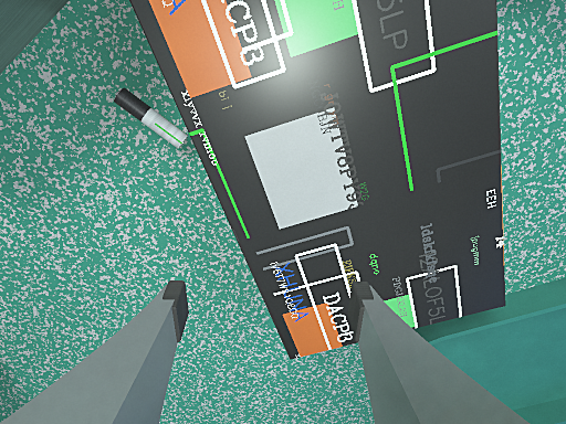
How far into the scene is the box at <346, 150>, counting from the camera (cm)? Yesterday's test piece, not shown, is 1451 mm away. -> Approximately 18 centimeters.
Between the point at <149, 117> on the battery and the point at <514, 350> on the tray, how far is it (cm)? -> Approximately 35.8 centimeters.
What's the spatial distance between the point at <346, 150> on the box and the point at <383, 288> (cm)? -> Approximately 9.4 centimeters.
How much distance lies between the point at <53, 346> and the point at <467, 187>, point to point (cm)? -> Approximately 34 centimeters.
